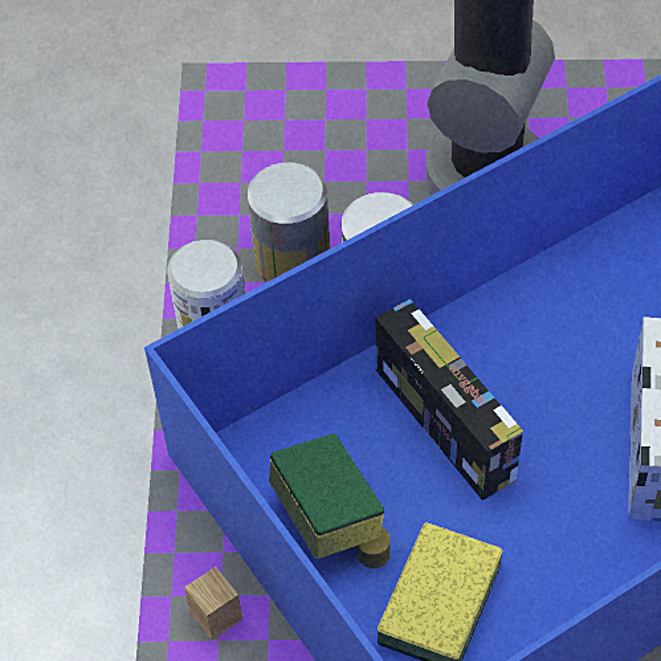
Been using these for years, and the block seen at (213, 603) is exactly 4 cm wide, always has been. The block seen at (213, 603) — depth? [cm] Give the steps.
Actual span = 4.0 cm (as stated)
Edge pixels: (193, 616), (234, 589)
Span in the image = sqrt((234 - 193)^2 + (616 - 589)^2) = 49 px
Focal length: about 1660 px
Depth = focal length * actual span / span in the image = 1660 * 4.0 / 49 = 135.5 cm
